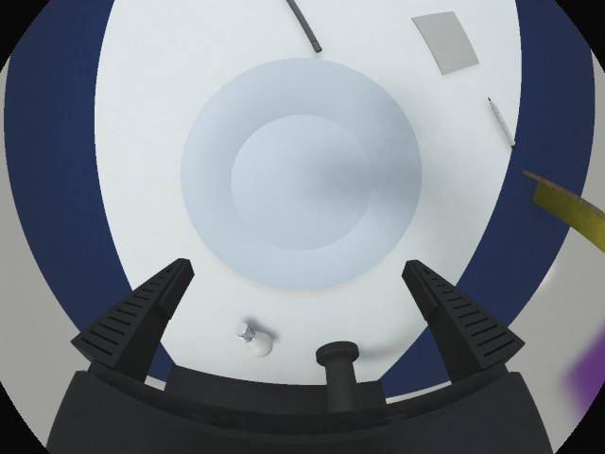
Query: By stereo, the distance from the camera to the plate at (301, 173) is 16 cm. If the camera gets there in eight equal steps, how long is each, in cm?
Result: 2
